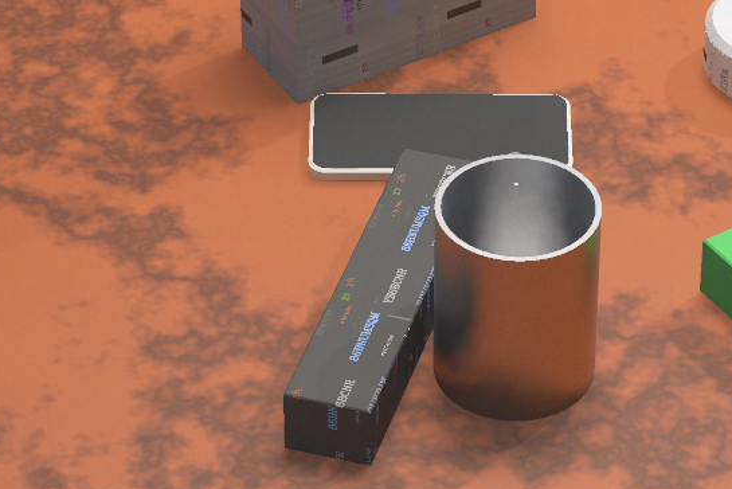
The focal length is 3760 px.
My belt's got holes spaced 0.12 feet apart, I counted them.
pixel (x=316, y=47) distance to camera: 6.8 feet.
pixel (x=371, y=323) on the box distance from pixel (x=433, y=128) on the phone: 0.6 feet.
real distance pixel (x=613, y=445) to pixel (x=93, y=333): 0.9 feet.
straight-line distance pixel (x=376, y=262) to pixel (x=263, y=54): 0.7 feet.
